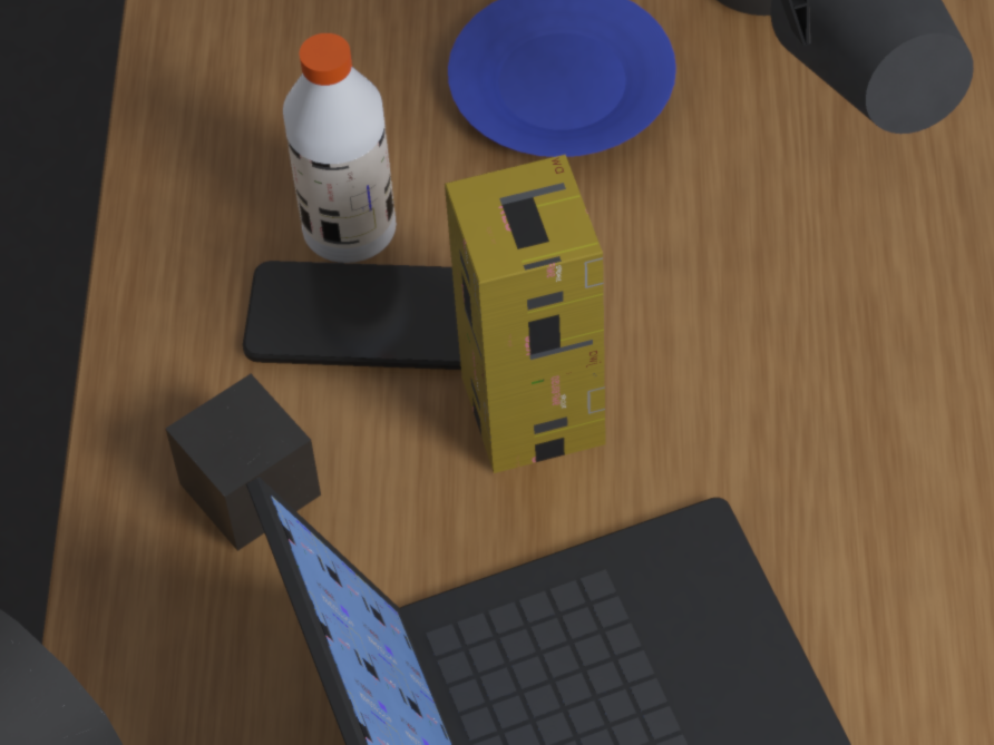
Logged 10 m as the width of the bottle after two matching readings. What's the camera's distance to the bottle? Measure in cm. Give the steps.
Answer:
10 m can't be right, so I'll go by the picture.
Real span: about 5.8 cm
Edge pixels: (290, 153), (385, 141)
Apparent span = sqrt((385 - 290)^2 + (153 - 141)^2) = 96 px
Focal length: about 2640 px
Depth = focal length * real span / apparent span = 2640 * 5.8 / 96 = 159.5 cm
